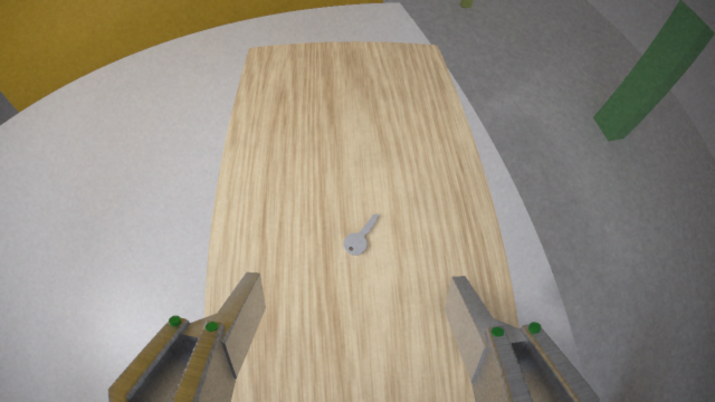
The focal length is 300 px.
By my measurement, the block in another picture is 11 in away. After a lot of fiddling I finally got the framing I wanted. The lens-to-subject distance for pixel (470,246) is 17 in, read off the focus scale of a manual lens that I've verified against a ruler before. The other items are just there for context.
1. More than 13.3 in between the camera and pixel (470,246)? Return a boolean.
True
